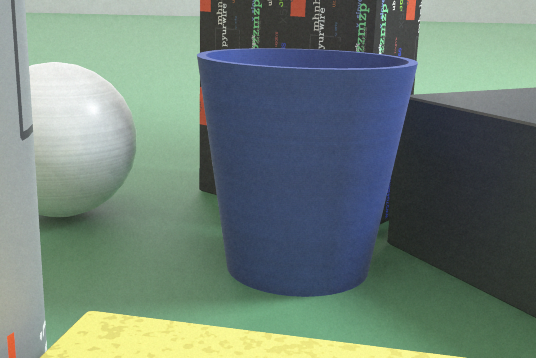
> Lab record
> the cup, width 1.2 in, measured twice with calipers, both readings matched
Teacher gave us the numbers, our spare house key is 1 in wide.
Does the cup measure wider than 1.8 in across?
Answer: No.
